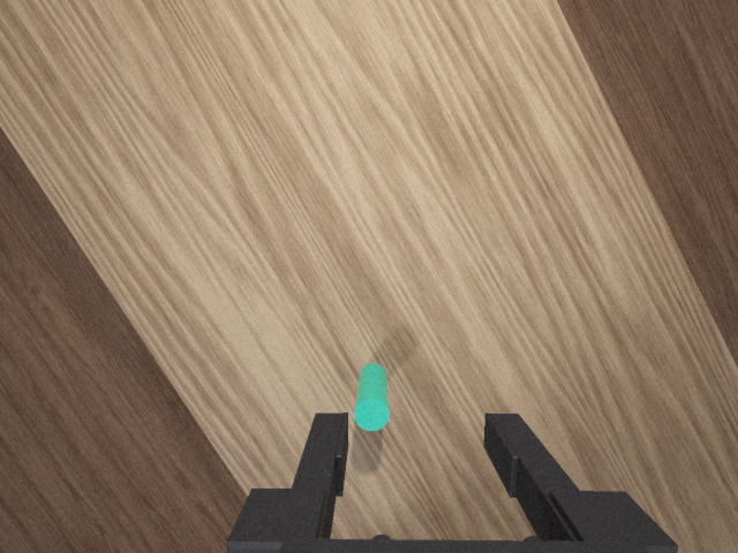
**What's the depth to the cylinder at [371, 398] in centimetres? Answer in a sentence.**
The camera sees the cylinder at [371, 398] at a depth of 26.7 centimetres.

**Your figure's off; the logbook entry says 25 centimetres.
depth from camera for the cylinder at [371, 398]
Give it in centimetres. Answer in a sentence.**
Measured from the camera, the cylinder at [371, 398] is 25 centimetres away.

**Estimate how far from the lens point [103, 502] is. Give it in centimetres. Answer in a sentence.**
In camera coordinates, point [103, 502] has a depth of 118.1 centimetres.

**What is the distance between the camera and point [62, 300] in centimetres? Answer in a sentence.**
The range from the camera to point [62, 300] is 110 centimetres.

